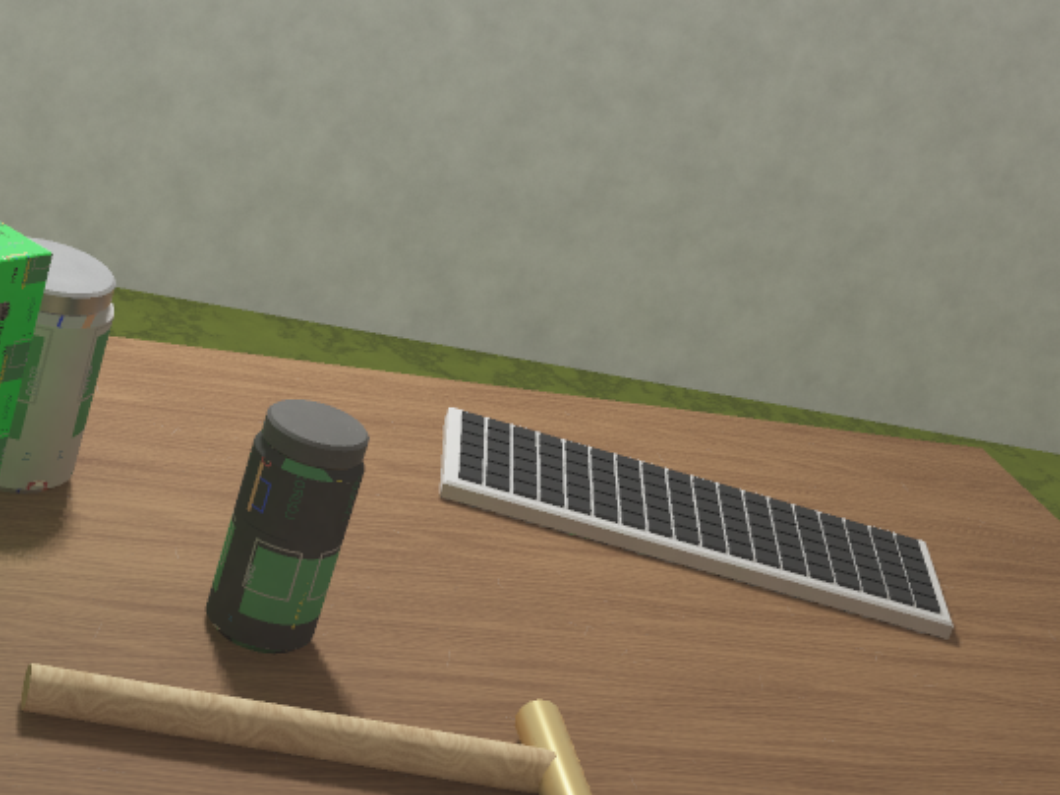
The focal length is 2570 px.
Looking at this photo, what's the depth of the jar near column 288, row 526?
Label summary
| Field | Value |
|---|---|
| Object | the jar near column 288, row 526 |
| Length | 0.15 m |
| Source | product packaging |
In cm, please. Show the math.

True span = 15.0 cm, as given
Opposite edges: (252, 650), (324, 404)
Span in pixels = sqrt((324 - 252)^2 + (650 - 404)^2) = 256 px
Distance = focal length * true span / span in pixels = 2570 * 15.0 / 256 = 150.6 cm
